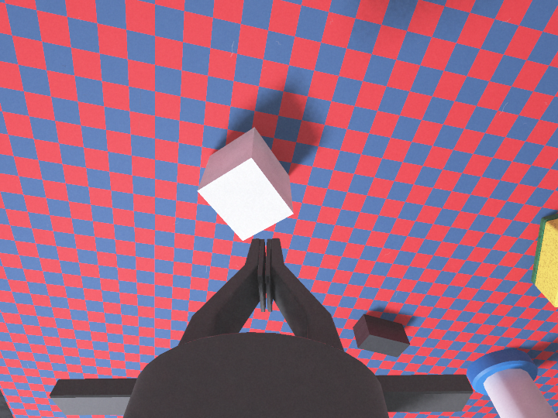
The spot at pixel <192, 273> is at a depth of 14.5 inches.
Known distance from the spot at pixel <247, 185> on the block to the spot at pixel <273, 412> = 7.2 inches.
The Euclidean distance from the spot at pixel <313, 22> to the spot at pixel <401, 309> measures 13.4 inches.
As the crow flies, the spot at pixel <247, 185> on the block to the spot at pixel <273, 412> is 7.2 inches.
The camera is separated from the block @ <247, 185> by 9.4 inches.
